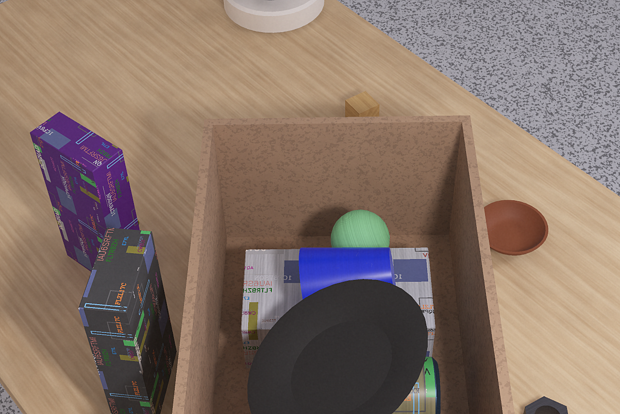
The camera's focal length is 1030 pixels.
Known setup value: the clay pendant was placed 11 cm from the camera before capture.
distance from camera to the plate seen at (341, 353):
86.7 cm
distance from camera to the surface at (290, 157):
103.3 cm
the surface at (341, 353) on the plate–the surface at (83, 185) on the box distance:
29.9 cm
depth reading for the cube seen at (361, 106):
122.3 cm
